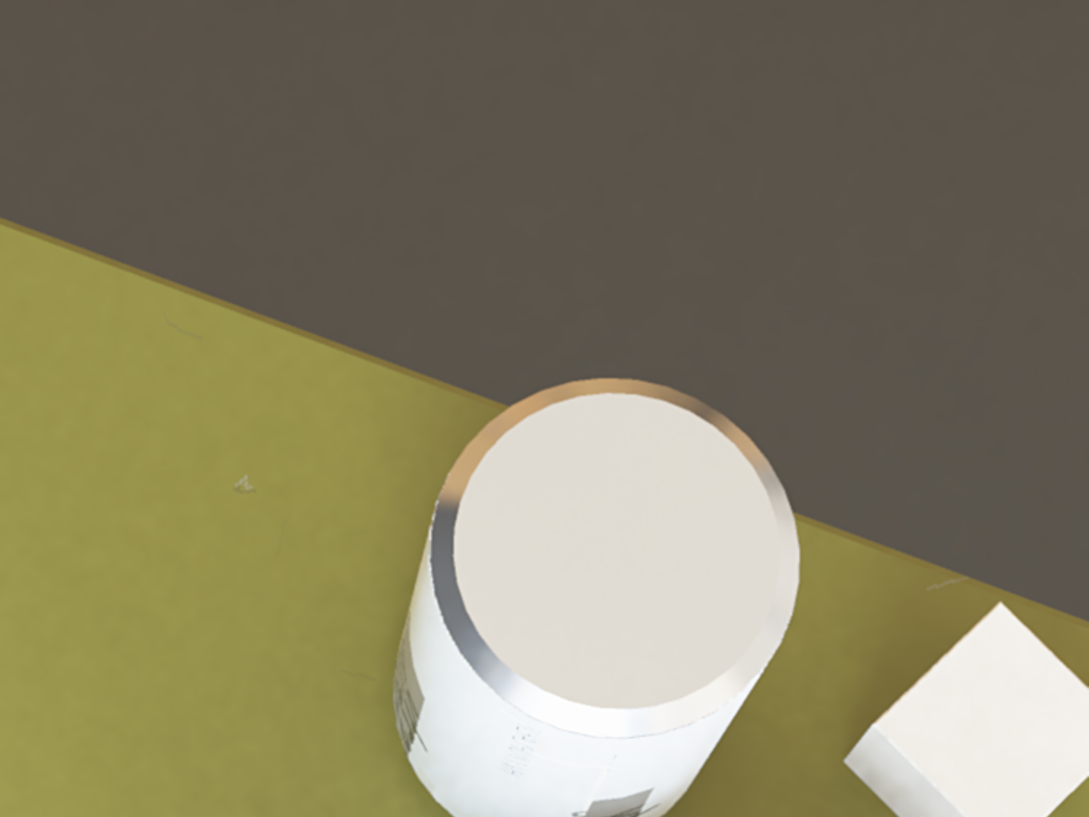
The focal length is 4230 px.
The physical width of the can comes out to 64 mm.
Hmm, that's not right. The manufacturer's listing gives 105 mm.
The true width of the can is 105 mm.
